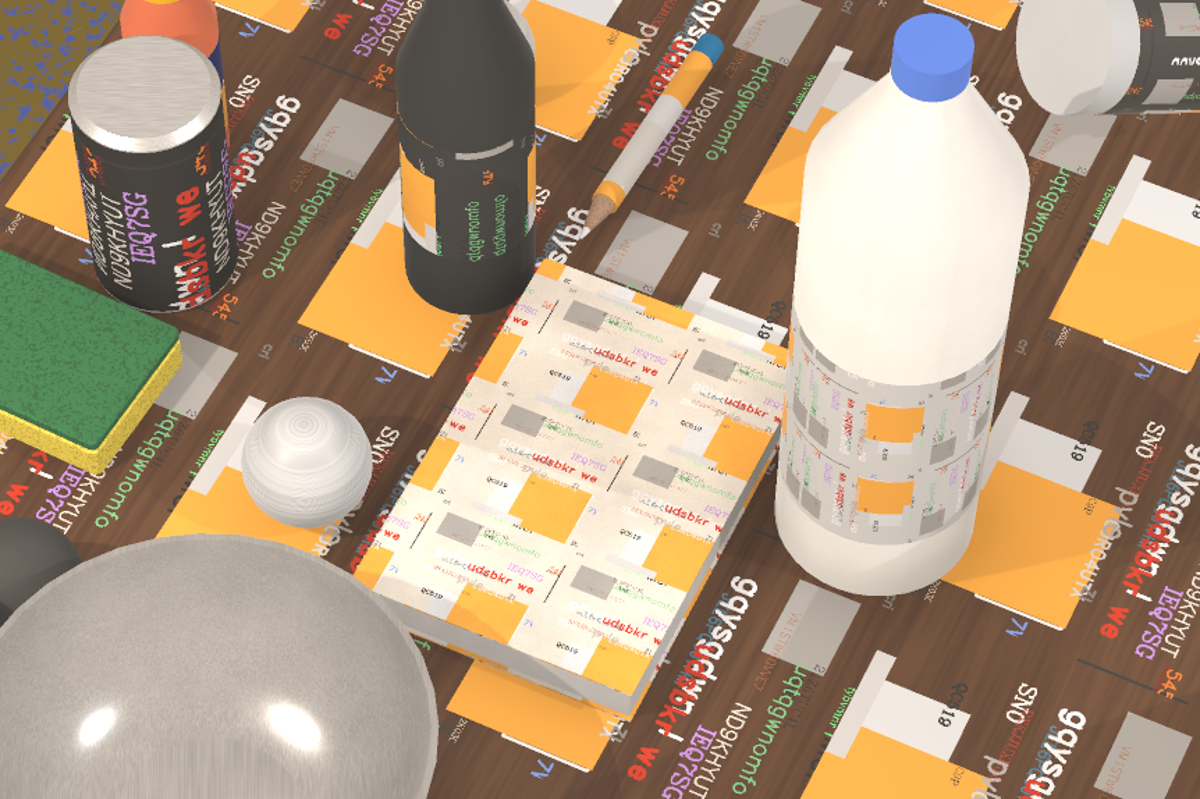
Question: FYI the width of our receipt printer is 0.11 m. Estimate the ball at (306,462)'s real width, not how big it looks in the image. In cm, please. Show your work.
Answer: Distance ~ 164.2 cm
Endpoints: (241, 462), (372, 462)
Size in pixels = 372 - 241 = 131 px
Focal length ~ 3830 px
Actual size = distance * size in pixels / focal length = 164.2 * 131 / 3830 = 5.6 cm
